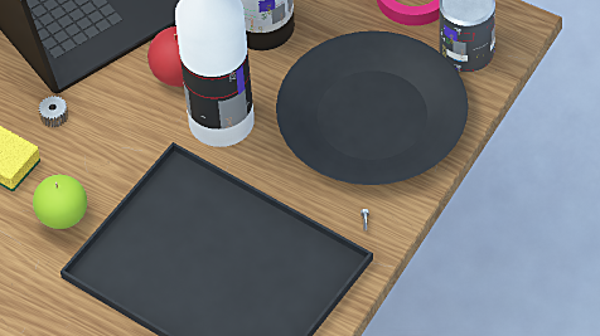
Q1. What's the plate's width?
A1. Maybe 0.25 m.

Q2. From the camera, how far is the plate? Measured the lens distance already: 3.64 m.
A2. That's 3.64 m.

